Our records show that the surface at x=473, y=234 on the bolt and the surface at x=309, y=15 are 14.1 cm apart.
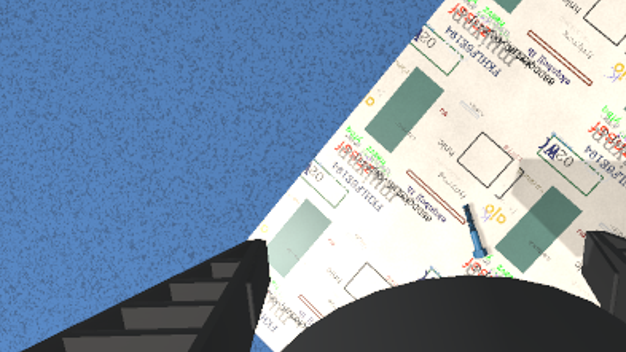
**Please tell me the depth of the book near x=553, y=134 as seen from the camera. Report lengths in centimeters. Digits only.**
27

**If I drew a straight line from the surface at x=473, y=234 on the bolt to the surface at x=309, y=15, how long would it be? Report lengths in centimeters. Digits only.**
14.1

